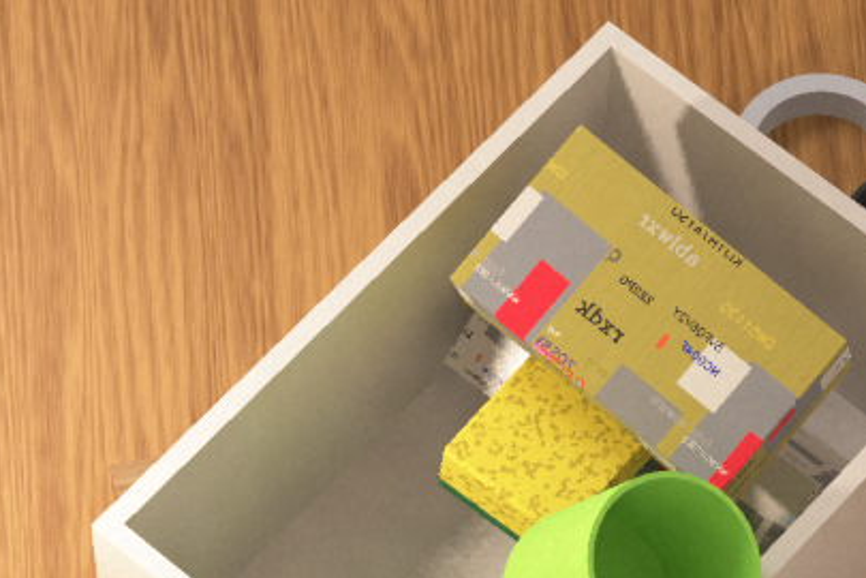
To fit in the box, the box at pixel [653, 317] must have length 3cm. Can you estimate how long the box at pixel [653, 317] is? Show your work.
Distance ≈ 236.6 cm
Opposite edges: (513, 203), (792, 434)
Apparent span = √((792 − 513)² + (434 − 203)²) = 362 px
Focal length ≈ 4890 px
Actual span = distance × apparent span ÷ focal length = 236.6 × 362 ÷ 4890 = 17.5 cm
